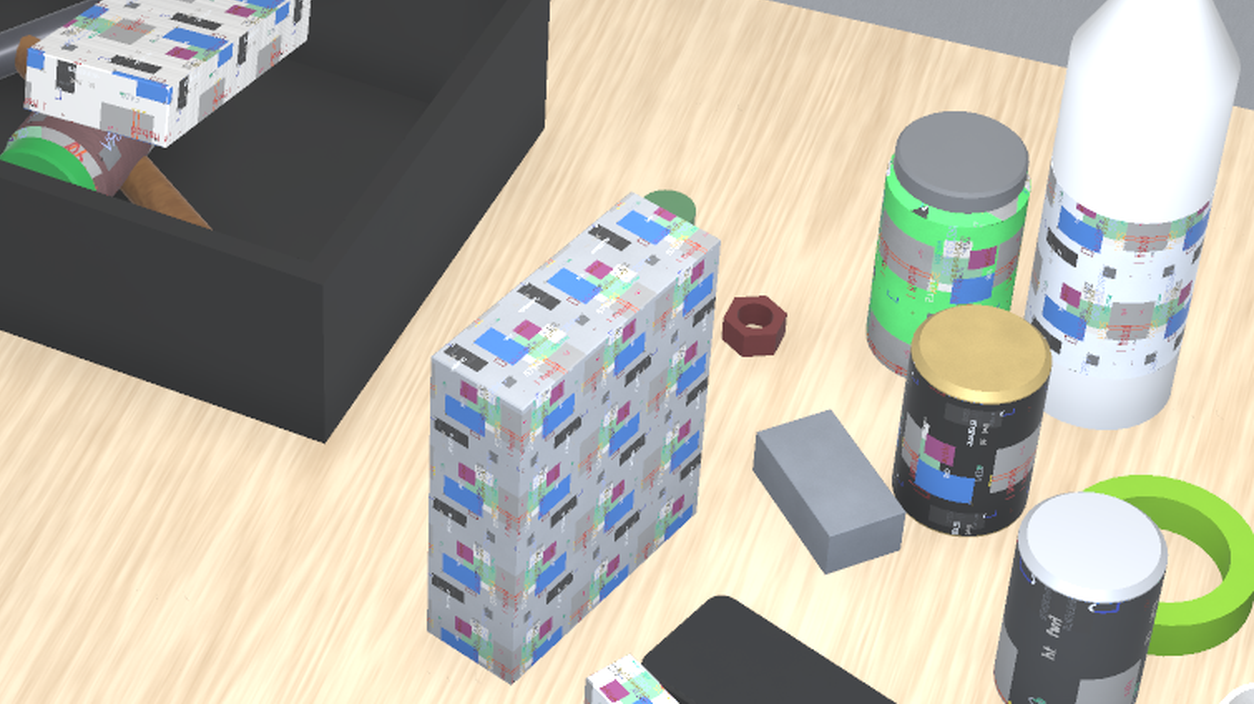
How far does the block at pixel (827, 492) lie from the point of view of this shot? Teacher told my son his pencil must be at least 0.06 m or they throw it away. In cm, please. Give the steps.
Real size: about 5.4 cm
Edges: (788, 518), (870, 462)
Size in the image = sqrt((870 - 788)^2 + (518 - 462)^2) = 99 px
Focal length: about 3400 px
Distance = focal length * real size / size in the image = 3400 * 5.4 / 99 = 185.5 cm
